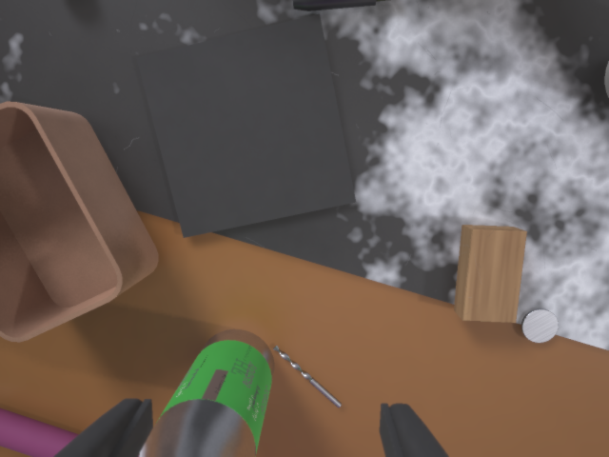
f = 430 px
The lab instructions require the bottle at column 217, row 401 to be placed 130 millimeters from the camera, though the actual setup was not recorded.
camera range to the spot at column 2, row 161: 227 millimeters
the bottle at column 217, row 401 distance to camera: 173 millimeters
